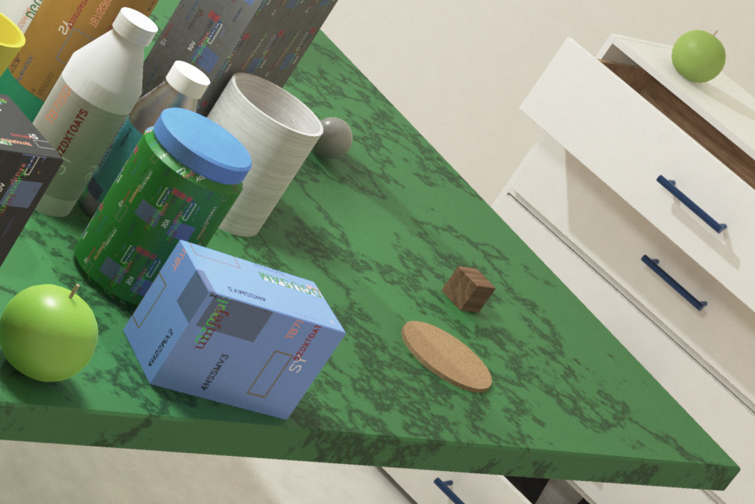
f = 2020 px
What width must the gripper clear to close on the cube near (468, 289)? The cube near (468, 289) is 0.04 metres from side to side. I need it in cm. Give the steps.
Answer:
Actual span ~ 4.0 cm, as given
So the width is 4.0 cm.
